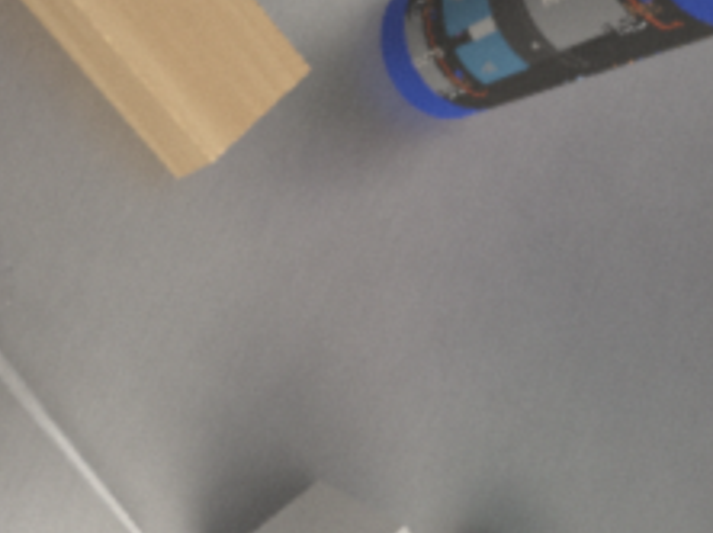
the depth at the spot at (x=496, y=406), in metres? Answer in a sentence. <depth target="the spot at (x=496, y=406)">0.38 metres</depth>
The distance between the lens and the spot at (x=496, y=406) is 0.38 m.
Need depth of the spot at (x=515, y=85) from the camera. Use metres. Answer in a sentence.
The depth of the spot at (x=515, y=85) is 0.317 m.
